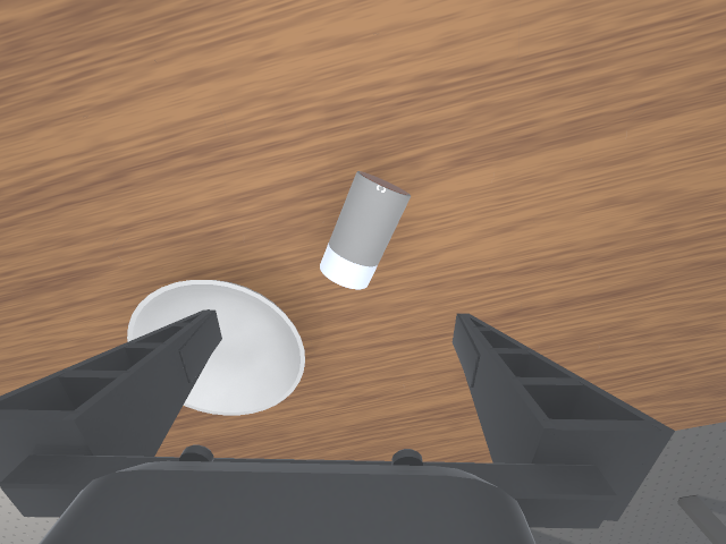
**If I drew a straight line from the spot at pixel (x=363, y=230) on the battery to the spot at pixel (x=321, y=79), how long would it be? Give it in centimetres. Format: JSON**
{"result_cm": 8.3}

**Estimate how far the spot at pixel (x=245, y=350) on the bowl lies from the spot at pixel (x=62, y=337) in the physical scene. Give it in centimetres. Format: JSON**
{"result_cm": 13.4}

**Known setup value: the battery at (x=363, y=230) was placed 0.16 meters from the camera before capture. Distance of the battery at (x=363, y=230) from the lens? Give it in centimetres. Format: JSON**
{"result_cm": 16}

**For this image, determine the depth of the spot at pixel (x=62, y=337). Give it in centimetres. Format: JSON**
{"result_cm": 22.1}

